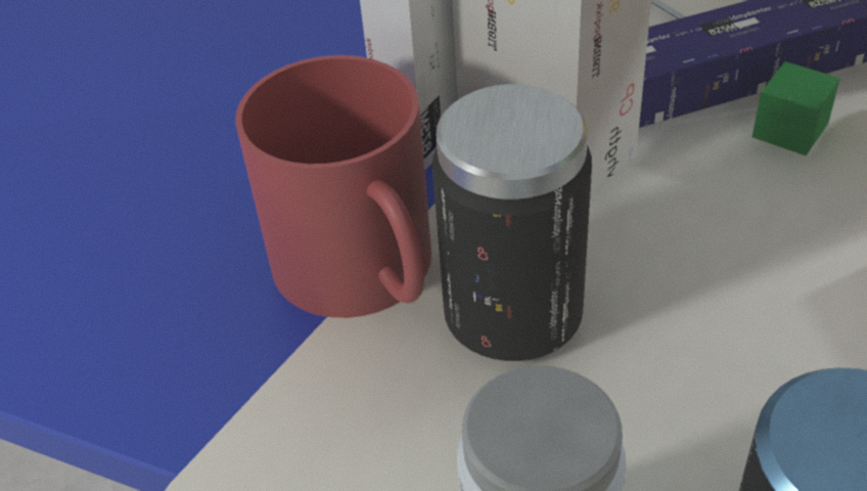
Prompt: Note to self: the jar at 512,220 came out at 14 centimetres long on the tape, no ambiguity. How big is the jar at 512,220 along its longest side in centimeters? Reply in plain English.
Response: 14 centimetres.

